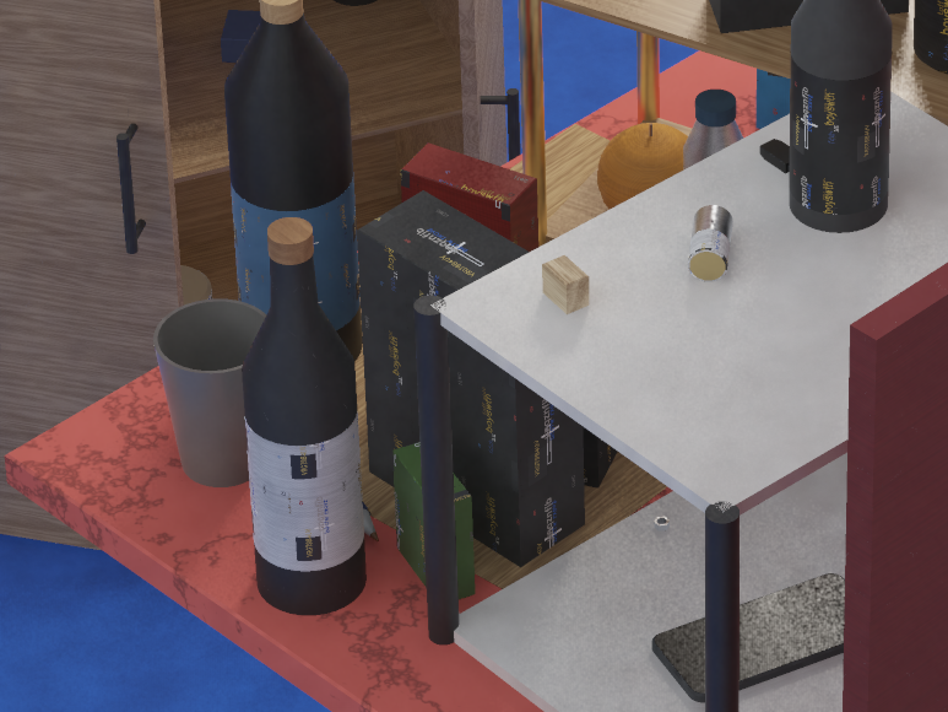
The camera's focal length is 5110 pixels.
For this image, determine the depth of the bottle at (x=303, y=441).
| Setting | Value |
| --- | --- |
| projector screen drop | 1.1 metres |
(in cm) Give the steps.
True size: about 7.5 cm
Edges: (245, 419), (357, 413)
Size in pixels = sqrt((357 - 245)^2 + (419 - 413)^2) = 112 px
Distance from the camera = focal length * true size / size in pixels = 5110 * 7.5 / 112 = 342.2 cm
